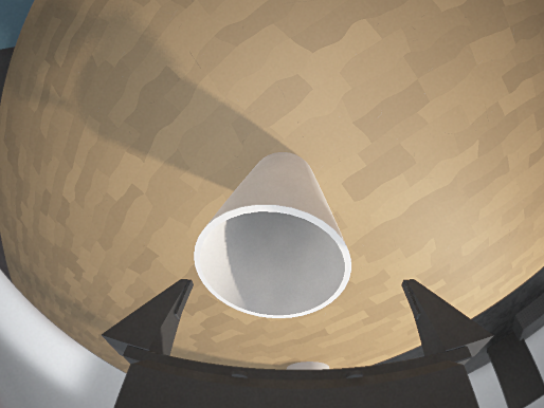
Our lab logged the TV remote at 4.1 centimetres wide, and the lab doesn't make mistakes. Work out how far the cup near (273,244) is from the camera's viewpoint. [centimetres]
Maybe 17.5 centimetres.
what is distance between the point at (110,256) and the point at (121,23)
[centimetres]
28.6 centimetres
